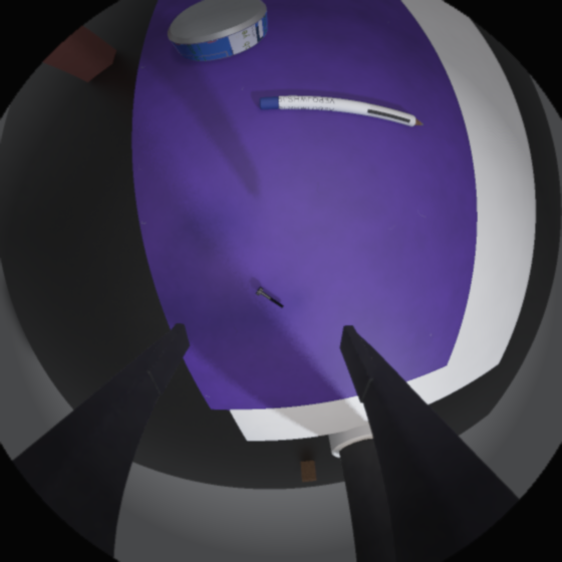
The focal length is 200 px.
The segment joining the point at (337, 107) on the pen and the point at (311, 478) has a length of 108.4 inches.
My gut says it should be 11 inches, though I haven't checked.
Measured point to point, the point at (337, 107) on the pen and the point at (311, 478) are 108.4 inches apart.
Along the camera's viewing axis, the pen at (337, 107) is 4.1 inches out.
